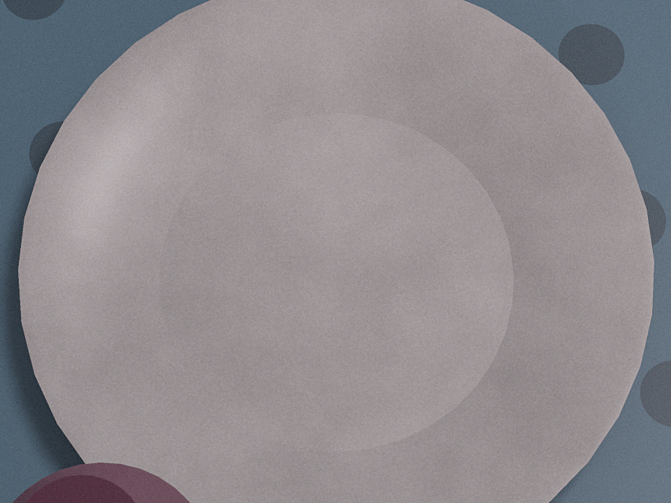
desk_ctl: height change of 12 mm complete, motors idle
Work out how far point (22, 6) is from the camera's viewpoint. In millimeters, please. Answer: 772 mm or so.
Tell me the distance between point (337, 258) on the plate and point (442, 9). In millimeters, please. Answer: My estimate is 81 mm.
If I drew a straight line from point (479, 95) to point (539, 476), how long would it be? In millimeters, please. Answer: Straight line: 117 mm.
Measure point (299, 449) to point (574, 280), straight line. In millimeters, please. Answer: approx 93 mm
